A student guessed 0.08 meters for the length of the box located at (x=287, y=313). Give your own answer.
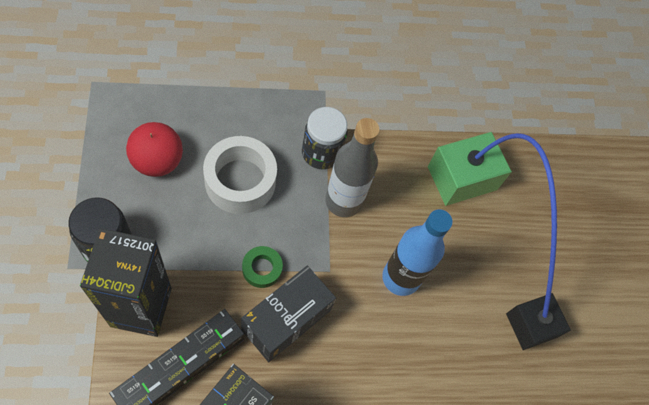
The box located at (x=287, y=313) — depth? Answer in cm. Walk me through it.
Real span ≈ 12.7 cm
Edges: (252, 342), (323, 283)
Apparent span = √((323 - 252)² + (342 - 283)²) = 92 px
Focal length ≈ 700 px
Distance from the camera = focal length · real span / apparent span = 700 · 12.7 / 92 = 96.6 cm
